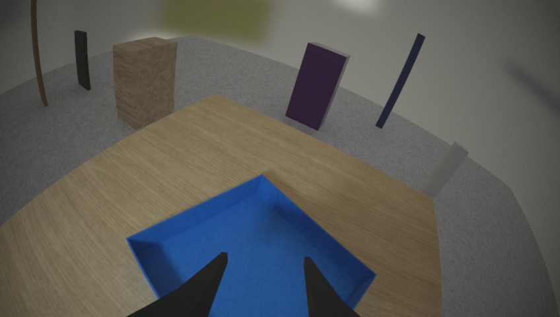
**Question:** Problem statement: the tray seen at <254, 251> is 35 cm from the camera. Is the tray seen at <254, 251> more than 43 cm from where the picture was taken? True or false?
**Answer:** false

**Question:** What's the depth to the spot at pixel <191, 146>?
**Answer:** about 51.4 cm

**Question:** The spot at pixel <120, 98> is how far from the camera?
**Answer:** about 193.2 cm

